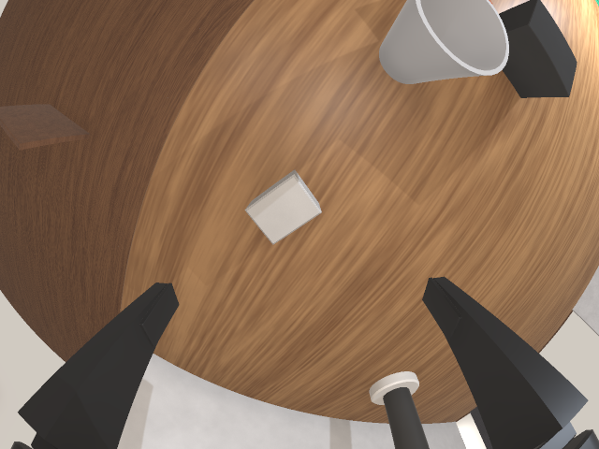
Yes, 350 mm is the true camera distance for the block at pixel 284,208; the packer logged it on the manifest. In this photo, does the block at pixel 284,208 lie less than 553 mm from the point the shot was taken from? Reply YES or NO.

YES.

